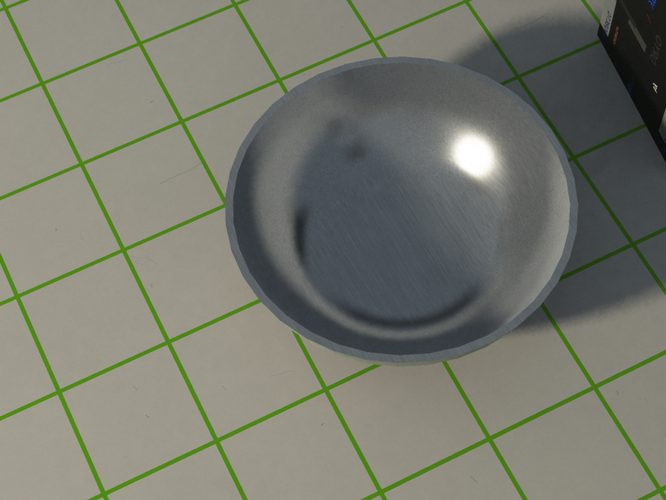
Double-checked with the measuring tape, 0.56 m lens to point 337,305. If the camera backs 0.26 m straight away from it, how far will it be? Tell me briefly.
That would be 0.82 m.
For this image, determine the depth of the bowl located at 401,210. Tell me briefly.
That's 0.58 m.
